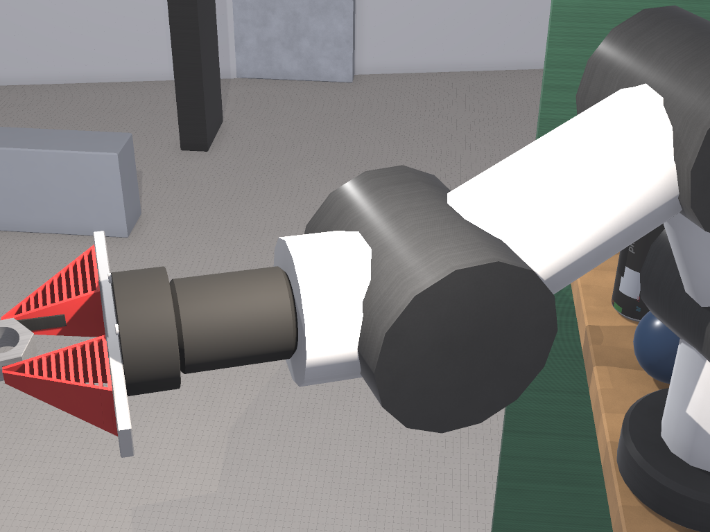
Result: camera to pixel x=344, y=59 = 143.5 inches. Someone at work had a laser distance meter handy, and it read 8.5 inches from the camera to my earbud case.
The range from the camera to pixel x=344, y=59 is 143.5 inches.
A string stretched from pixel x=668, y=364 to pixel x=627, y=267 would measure 4.7 inches.
